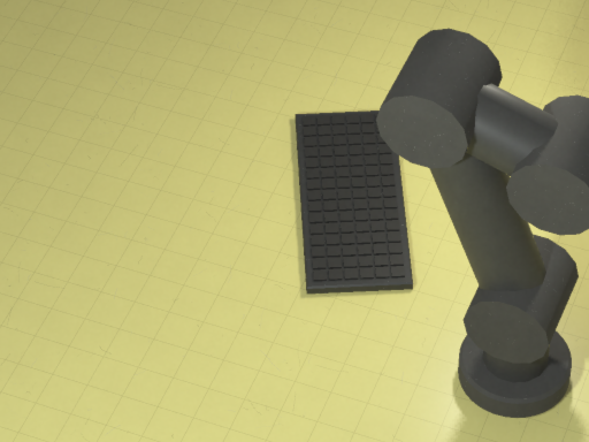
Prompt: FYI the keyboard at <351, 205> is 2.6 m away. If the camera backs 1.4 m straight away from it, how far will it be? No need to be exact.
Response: 4 m.

